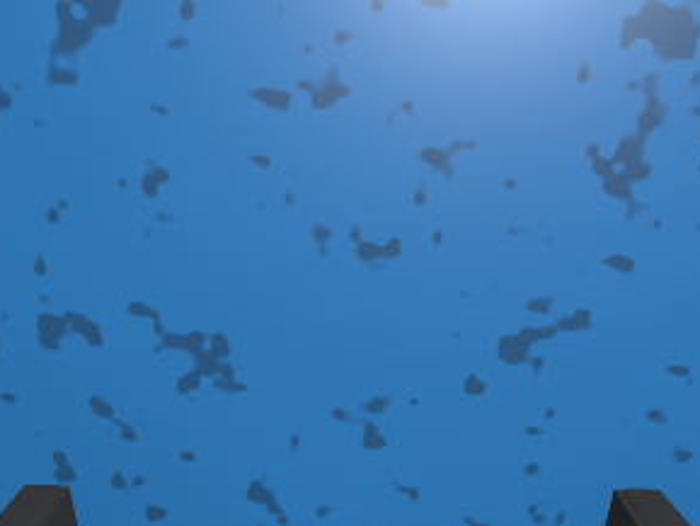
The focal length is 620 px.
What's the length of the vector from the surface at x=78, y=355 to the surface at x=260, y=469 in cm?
3.2
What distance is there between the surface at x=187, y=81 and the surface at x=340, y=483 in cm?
6.1
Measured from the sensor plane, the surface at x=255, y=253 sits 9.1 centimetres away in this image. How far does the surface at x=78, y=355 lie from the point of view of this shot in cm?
9.5
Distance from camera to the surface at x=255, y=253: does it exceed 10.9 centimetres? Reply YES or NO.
NO
